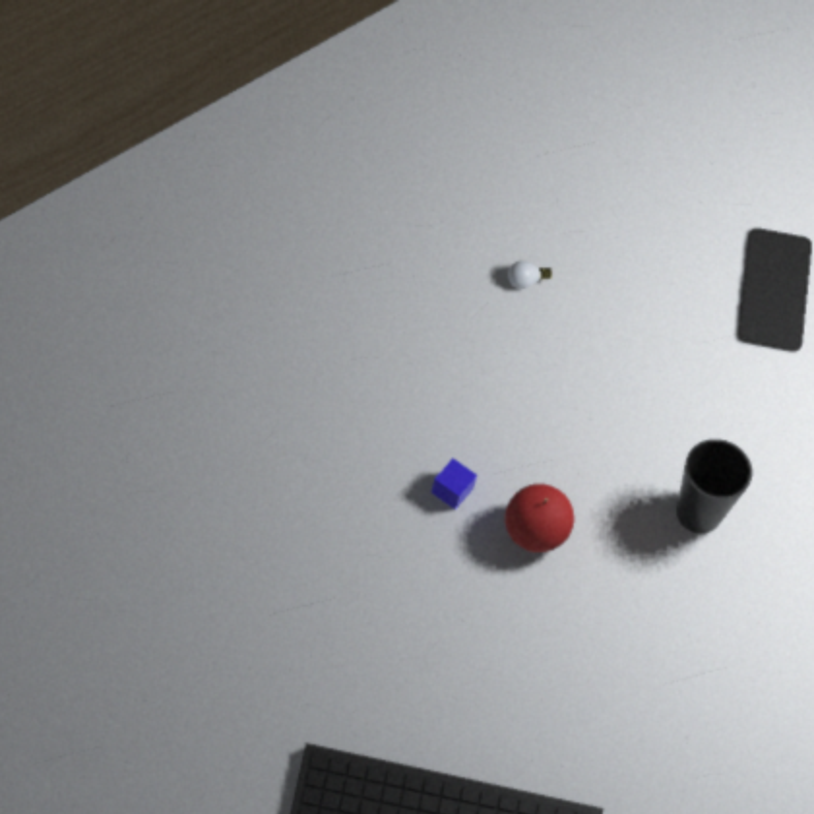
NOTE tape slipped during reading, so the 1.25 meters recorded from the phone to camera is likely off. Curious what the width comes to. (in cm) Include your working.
Depth ~ 322.3 cm
Edges: (742, 286), (808, 293)
Span in pixels = sqrt((808 - 742)**2 + (293 - 286)**2) = 66 px
Focal length ~ 2960 px
Actual span = depth * span in pixels / focal length = 322.3 * 66 / 2960 = 7.2 cm
